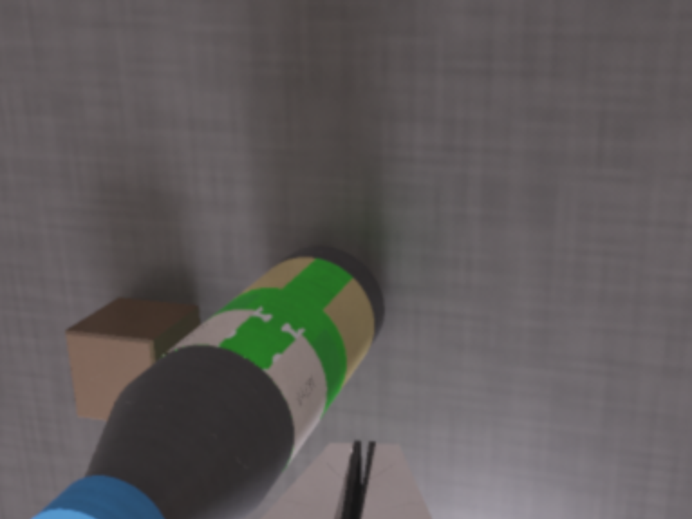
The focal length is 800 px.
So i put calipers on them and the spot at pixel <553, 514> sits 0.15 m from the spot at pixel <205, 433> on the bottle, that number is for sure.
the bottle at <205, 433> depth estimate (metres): 0.174
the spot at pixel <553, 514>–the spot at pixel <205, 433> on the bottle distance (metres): 0.15
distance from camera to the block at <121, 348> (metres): 0.267
